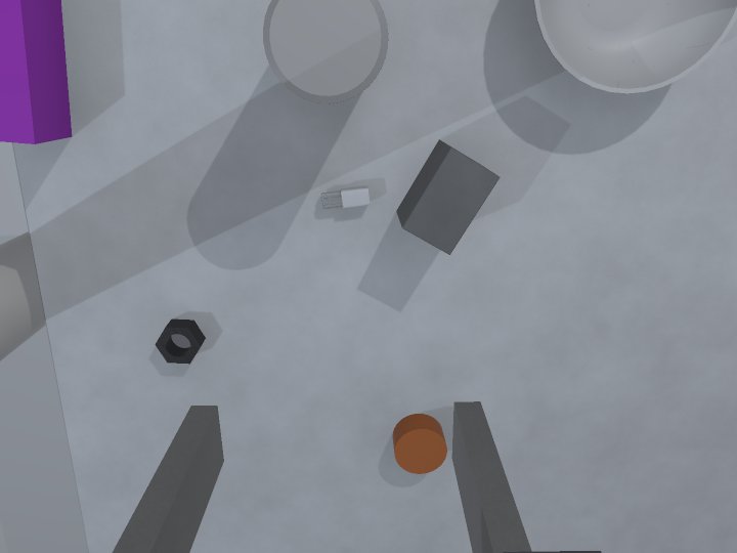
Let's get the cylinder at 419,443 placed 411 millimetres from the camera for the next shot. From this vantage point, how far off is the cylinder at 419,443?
496 millimetres
